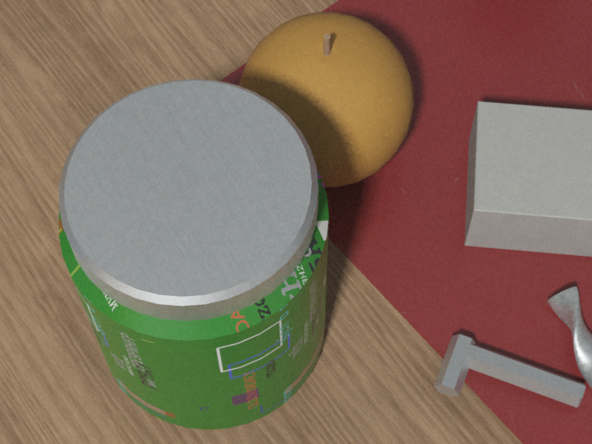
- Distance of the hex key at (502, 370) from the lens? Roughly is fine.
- 44 centimetres.
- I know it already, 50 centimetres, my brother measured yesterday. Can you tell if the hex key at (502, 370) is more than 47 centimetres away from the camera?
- Yes.
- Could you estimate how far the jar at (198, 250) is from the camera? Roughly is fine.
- 40 centimetres.
